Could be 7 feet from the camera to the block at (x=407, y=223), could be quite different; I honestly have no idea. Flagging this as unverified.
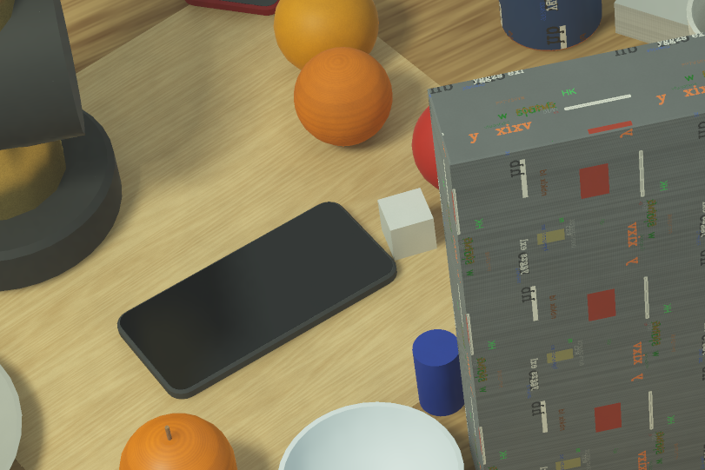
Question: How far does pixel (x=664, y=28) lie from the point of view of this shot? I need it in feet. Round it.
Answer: The camera sees pixel (x=664, y=28) at a depth of 6 feet.

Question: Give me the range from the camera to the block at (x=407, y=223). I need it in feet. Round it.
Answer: The depth of the block at (x=407, y=223) is 5 feet.

